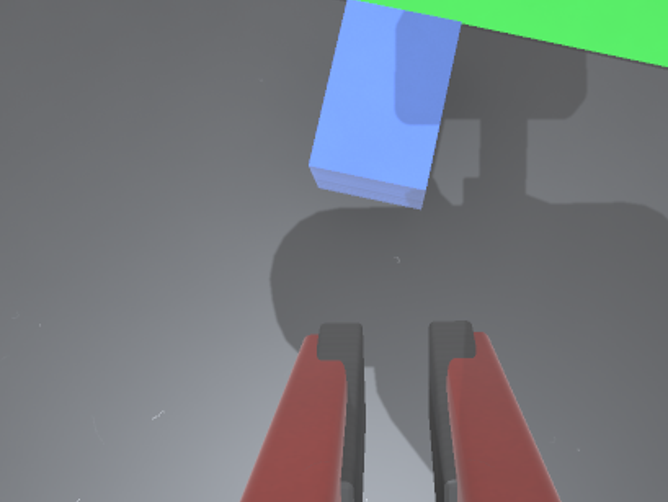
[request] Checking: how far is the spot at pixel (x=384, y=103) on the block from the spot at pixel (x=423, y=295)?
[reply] Approx. 7.3 cm.
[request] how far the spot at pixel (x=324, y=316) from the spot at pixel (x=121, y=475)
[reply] Approx. 9.1 cm.
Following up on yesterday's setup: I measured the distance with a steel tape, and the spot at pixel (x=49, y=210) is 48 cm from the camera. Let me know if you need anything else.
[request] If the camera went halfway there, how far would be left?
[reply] 24 cm.
